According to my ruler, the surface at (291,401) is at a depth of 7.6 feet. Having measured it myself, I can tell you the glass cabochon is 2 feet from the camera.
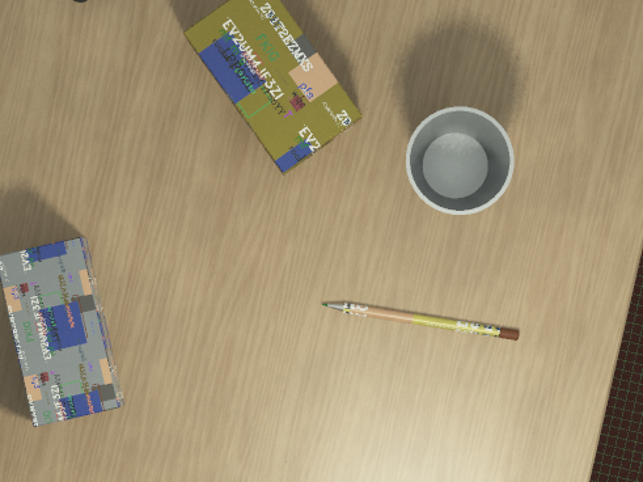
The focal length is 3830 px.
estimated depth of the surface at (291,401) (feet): 7.6
